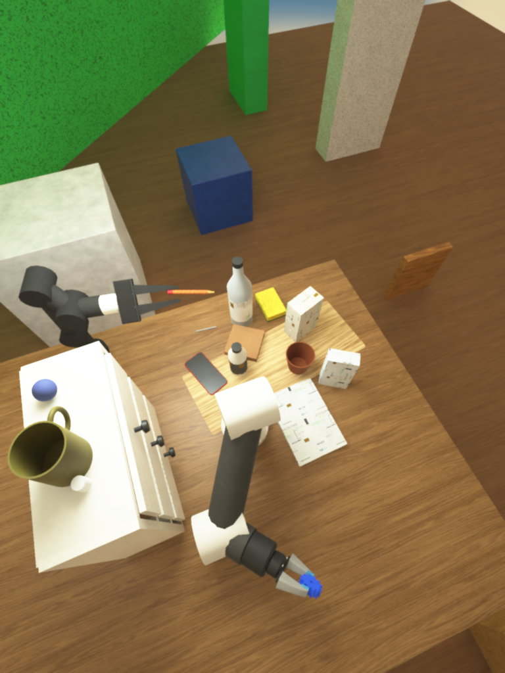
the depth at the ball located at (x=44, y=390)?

64.4 cm from the camera.

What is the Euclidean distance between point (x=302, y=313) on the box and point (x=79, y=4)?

Roughly 329.3 cm in a straight line.

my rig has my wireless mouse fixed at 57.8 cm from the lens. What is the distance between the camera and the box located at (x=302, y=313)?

Maybe 103.9 cm.

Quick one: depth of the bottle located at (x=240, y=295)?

Maybe 105.3 cm.

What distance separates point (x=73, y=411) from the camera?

Close to 66.3 cm.

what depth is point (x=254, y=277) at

Around 244.1 cm.

